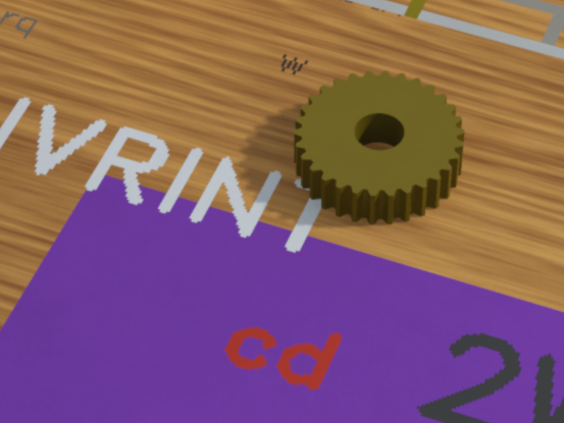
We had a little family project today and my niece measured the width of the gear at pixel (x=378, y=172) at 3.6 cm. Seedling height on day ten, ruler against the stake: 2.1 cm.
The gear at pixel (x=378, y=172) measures 3.6 cm across.
